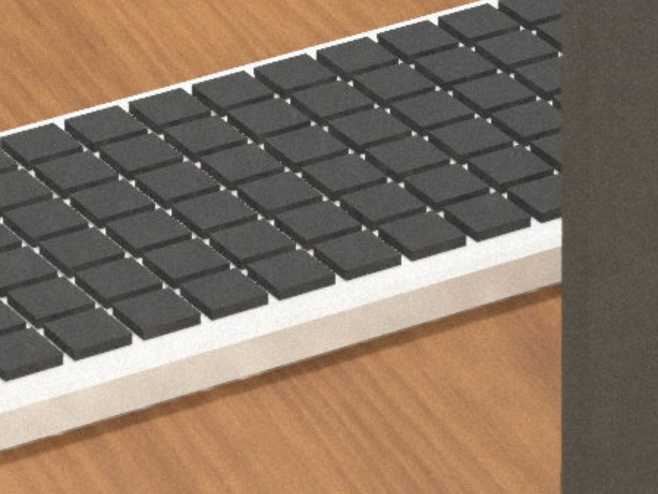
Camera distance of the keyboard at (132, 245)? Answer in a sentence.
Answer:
The range from the camera to the keyboard at (132, 245) is 142.6 cm.
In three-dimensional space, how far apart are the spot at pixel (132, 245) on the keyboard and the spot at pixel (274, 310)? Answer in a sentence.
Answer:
The spot at pixel (132, 245) on the keyboard and the spot at pixel (274, 310) are 4.6 cm apart.
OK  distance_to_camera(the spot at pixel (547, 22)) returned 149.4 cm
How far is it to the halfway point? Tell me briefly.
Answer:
That would be 74.7 cm.
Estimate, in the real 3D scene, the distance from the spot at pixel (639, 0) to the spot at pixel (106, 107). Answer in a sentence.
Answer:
The straight-line distance between the spot at pixel (639, 0) and the spot at pixel (106, 107) is 67.1 cm.
